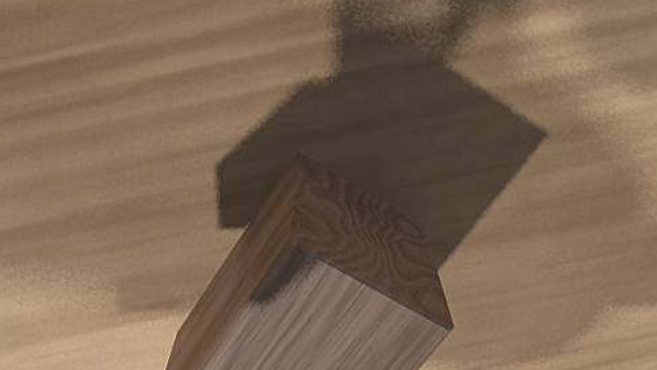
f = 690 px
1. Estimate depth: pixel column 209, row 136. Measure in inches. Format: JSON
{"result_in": 6.6}
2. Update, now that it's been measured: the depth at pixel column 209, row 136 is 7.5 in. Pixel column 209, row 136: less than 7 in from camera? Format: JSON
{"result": false}
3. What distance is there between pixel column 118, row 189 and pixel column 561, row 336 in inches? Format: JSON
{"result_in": 5.7}
